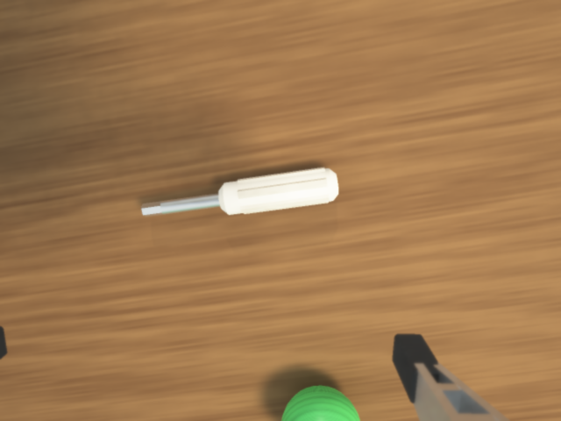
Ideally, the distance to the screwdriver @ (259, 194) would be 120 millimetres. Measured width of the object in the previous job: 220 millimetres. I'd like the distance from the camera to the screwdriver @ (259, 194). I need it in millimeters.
191 mm
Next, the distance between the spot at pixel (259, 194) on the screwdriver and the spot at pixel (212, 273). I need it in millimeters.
58 mm
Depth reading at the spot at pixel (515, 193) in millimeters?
203 mm
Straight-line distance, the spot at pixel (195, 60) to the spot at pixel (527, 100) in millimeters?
157 mm
